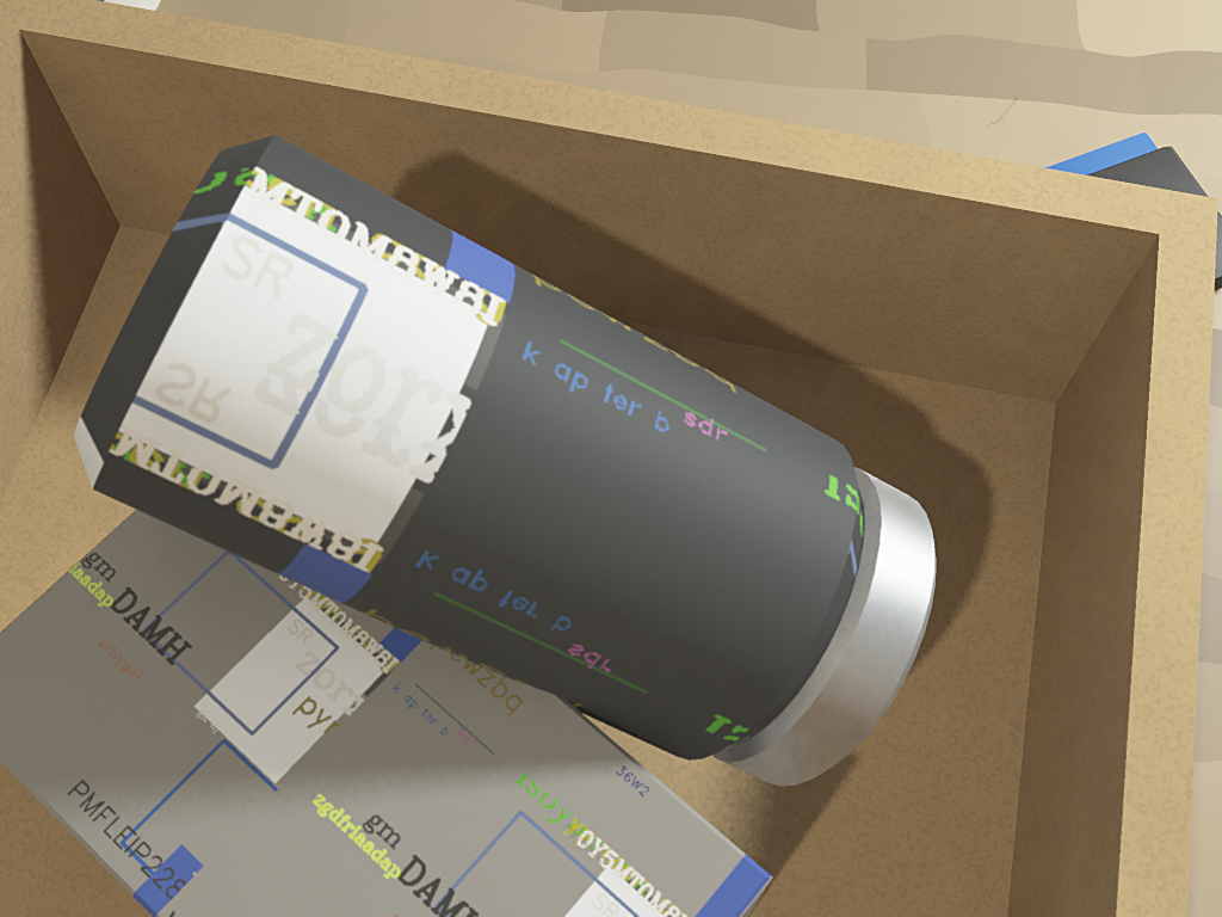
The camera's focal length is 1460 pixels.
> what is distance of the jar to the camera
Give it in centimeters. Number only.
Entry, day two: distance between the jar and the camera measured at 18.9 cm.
18.9
